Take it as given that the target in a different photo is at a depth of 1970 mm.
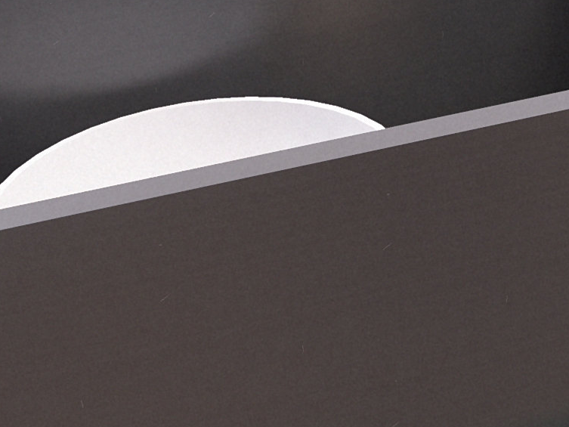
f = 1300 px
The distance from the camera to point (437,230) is 350 mm.
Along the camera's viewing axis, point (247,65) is 521 mm out.
